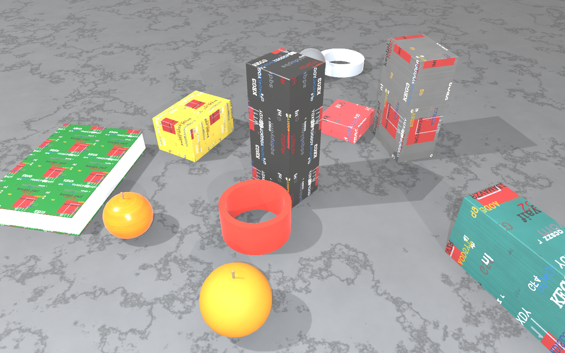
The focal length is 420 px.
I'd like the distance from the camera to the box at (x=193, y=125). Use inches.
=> 25.9
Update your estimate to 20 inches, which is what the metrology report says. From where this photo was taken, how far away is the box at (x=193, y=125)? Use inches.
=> 20
